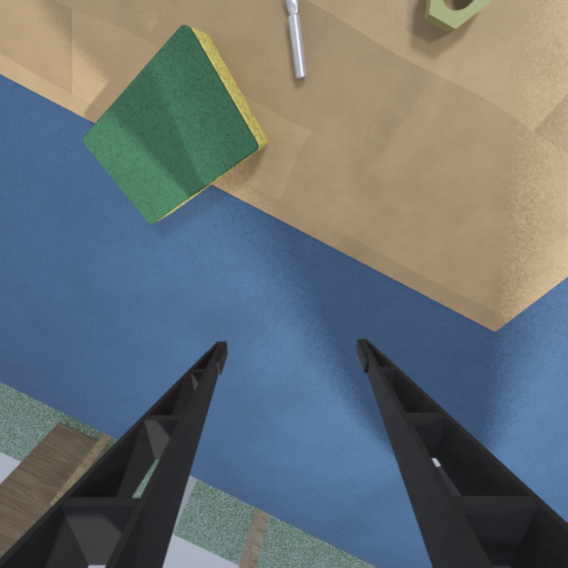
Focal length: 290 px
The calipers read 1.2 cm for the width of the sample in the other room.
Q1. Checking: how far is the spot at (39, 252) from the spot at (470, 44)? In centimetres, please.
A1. roughly 41.2 cm

